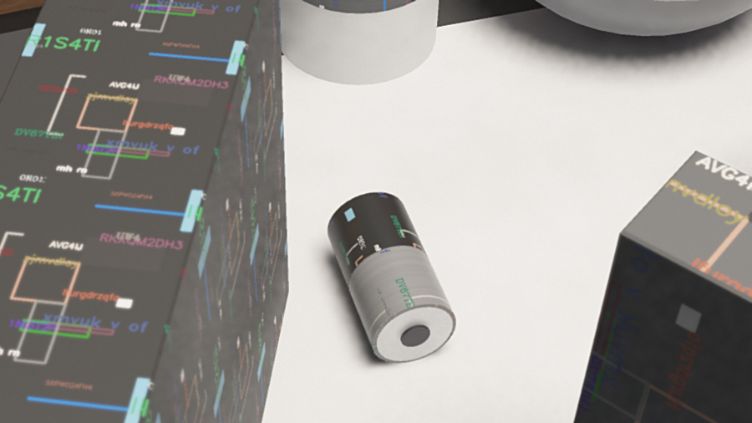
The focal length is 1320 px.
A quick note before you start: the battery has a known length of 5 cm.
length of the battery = 5 cm
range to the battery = 36 cm
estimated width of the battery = 2 cm
